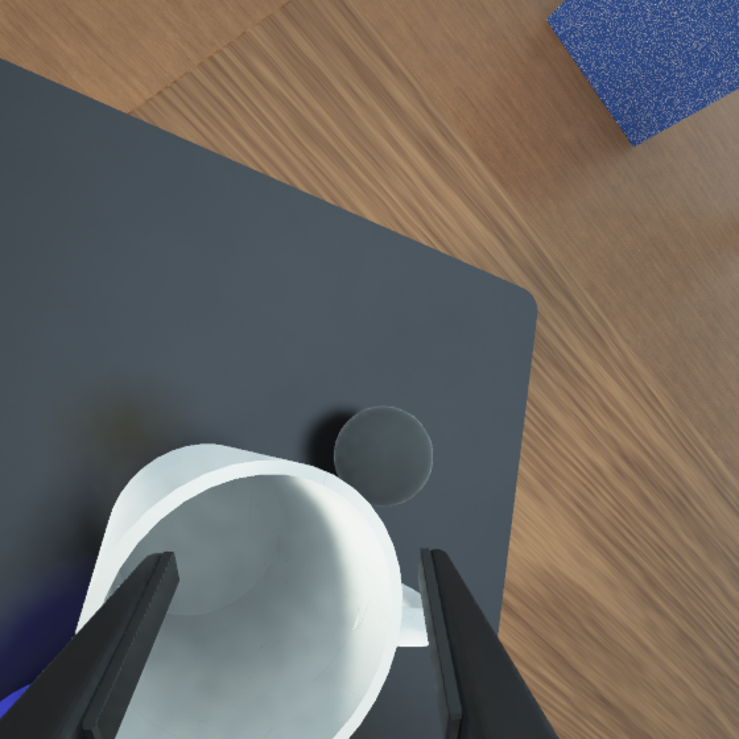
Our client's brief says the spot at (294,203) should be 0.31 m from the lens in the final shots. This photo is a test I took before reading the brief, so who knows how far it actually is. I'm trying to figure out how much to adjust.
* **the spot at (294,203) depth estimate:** 0.222 m.
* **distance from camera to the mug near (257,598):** 0.18 m.
